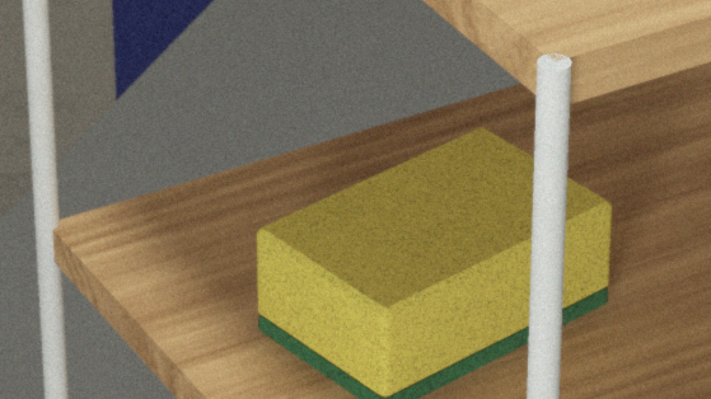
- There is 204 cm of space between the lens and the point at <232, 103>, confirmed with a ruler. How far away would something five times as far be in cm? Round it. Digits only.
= 1020
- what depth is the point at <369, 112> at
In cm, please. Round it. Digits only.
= 203
